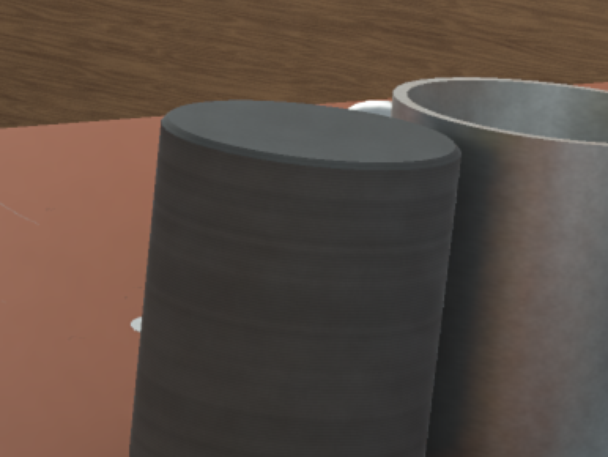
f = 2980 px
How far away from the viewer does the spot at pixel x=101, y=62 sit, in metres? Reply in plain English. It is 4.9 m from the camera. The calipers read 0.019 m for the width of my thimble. 4.9 m from the camera.
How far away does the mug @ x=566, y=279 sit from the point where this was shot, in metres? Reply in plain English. Depth: 0.693 m.
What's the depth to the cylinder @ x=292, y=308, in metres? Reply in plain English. The camera is 0.653 m from the cylinder @ x=292, y=308.
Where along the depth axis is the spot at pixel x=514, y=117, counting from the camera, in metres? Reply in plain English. 0.763 m.
